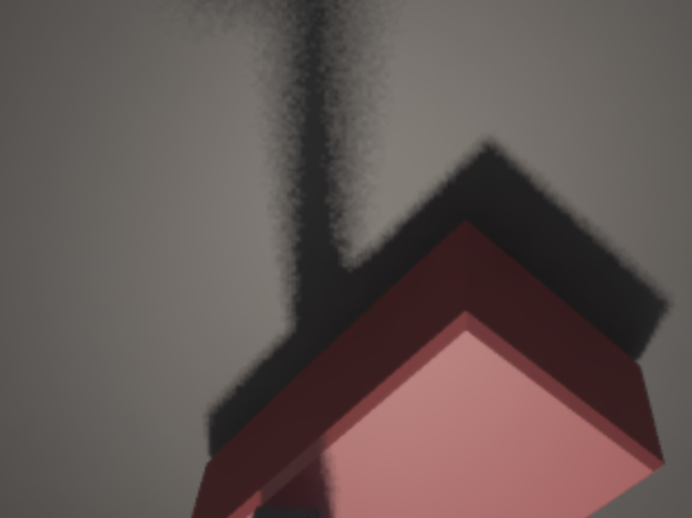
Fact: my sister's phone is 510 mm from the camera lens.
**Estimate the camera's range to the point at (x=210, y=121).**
116 mm

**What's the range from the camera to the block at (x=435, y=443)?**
110 mm

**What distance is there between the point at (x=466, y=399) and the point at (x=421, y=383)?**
6 mm

